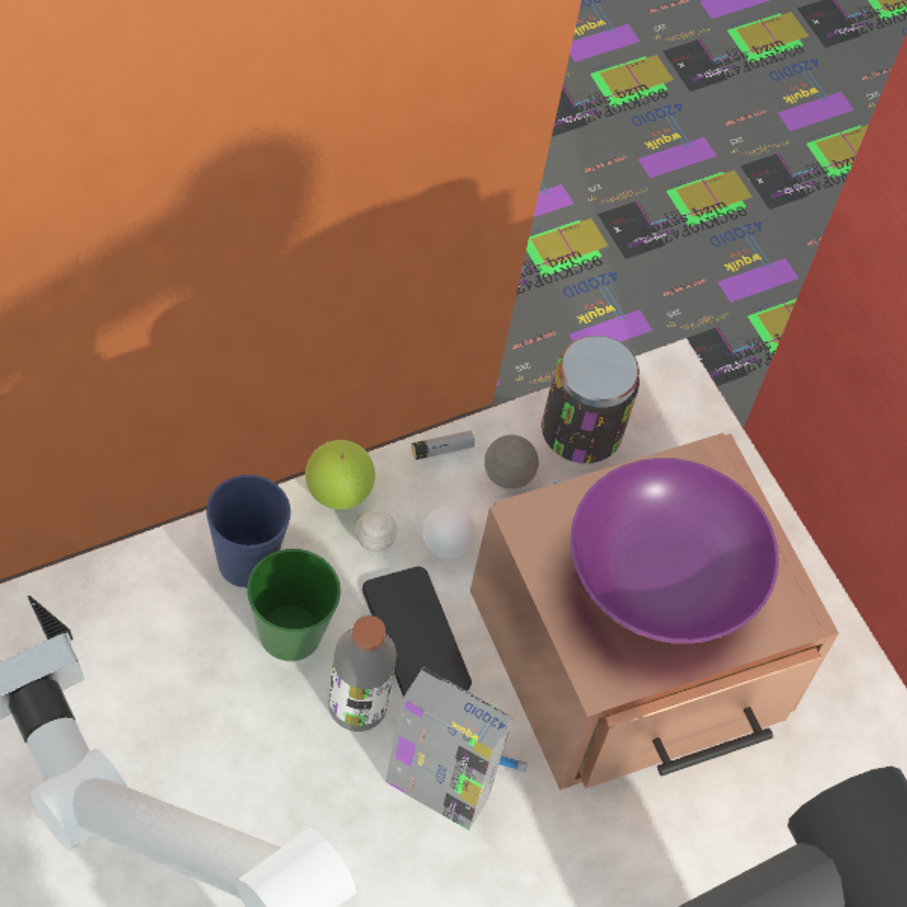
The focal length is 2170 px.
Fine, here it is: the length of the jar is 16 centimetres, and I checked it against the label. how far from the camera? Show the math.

Real size ≈ 16.0 cm (as stated)
Opposite edges: (569, 460), (610, 338)
Size in pixels = √((610 − 569)² + (460 − 338)²) = 129 px
Depth = focal length × real size ÷ size in pixels = 2170 × 16.0 ÷ 129 = 269.1 cm
